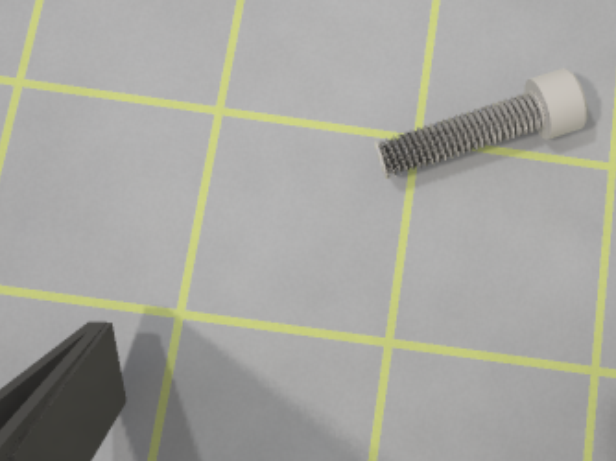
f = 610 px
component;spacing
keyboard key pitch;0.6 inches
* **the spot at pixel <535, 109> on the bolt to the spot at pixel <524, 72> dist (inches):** 0.6
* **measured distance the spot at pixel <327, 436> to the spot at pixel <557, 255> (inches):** 2.2
